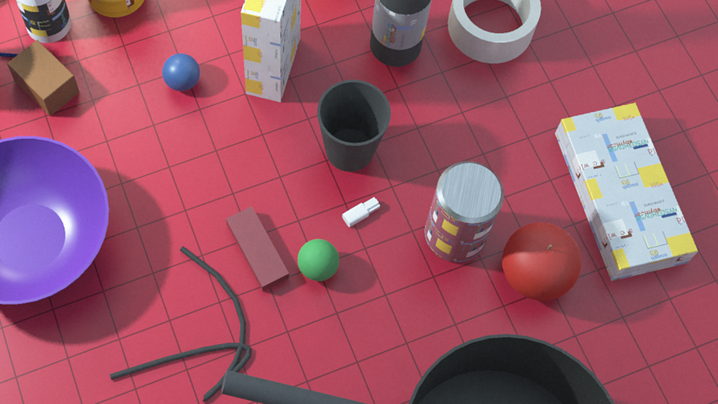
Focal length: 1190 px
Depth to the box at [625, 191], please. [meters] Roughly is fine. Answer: 1.3 meters
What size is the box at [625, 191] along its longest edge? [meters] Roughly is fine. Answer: 0.2 meters
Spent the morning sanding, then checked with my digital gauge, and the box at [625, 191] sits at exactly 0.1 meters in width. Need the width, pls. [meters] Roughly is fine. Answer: 0.1 meters
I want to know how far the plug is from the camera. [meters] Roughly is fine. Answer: 1.4 meters
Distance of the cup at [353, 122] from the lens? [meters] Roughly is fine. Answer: 1.4 meters
